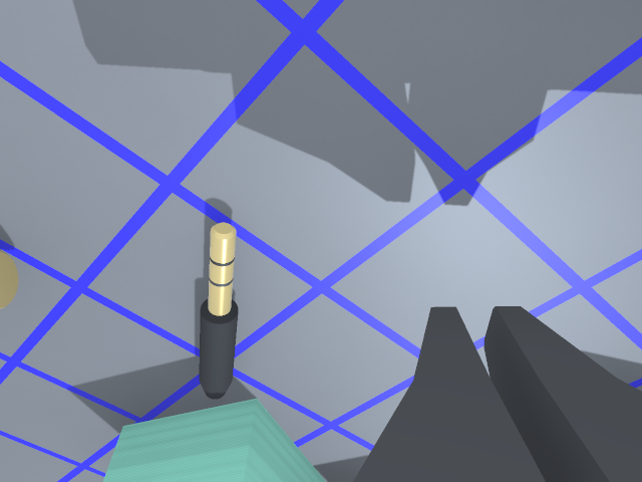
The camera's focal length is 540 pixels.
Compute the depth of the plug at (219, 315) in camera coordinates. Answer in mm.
approx. 150 mm
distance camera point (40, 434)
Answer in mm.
approx. 213 mm
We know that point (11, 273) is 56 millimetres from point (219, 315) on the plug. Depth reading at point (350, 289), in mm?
approx. 153 mm
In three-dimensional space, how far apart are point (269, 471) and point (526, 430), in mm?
approx. 110 mm
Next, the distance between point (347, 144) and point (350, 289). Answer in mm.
approx. 47 mm
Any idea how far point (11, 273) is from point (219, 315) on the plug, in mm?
56 mm
